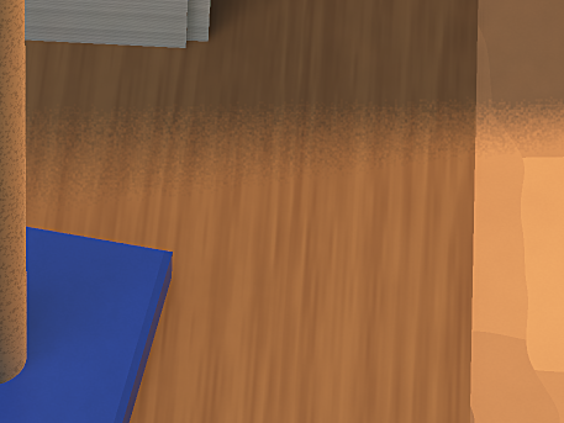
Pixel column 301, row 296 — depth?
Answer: 1003 millimeters.
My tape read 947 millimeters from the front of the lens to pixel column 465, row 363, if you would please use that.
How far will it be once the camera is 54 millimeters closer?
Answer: 893 millimeters.
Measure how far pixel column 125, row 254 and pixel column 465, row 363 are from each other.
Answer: 98 millimeters.
